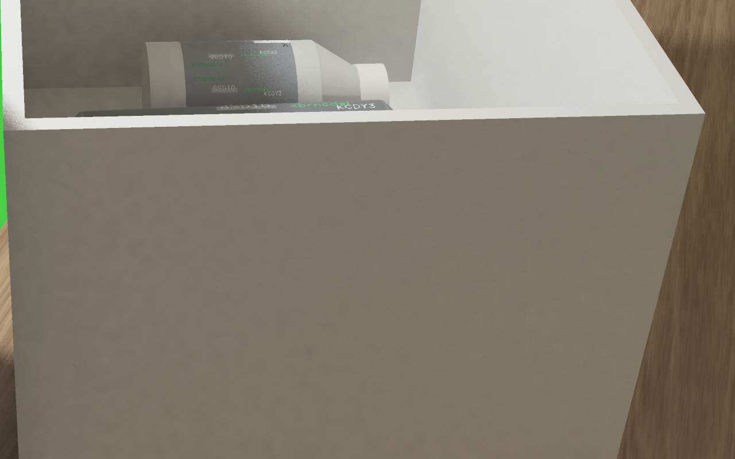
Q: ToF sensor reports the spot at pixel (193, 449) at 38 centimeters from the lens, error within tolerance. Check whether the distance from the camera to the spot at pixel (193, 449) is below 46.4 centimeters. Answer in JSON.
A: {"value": true}
